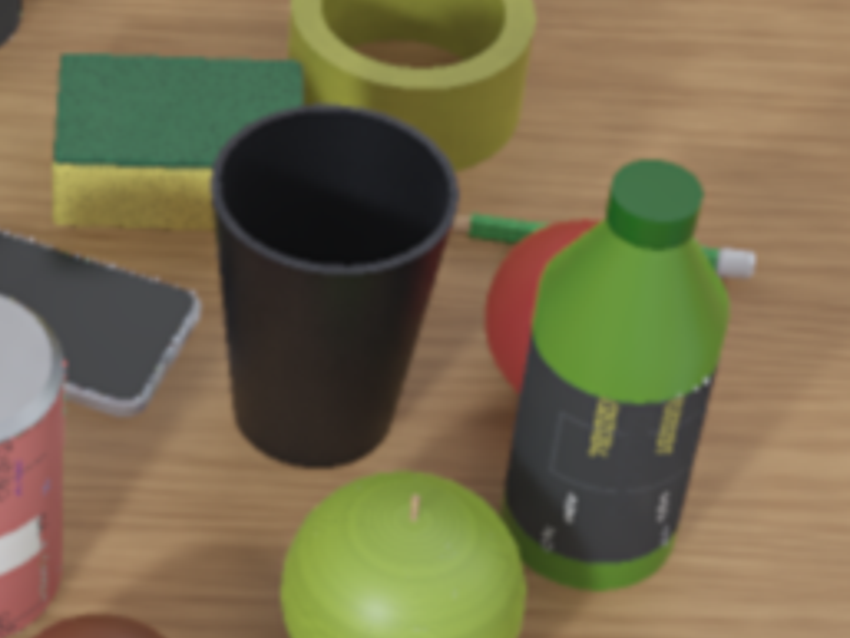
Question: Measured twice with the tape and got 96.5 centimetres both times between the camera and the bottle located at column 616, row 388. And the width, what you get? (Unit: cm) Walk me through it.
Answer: Distance = 96.5 cm (from the question)
Edge pixels: (528, 355), (710, 392)
Size in the image = √((710 − 528)² + (392 − 355)²) = 186 px
Focal length ≈ 2880 px
Real size = distance × size in the image ÷ focal length = 96.5 × 186 ÷ 2880 = 6.2 cm
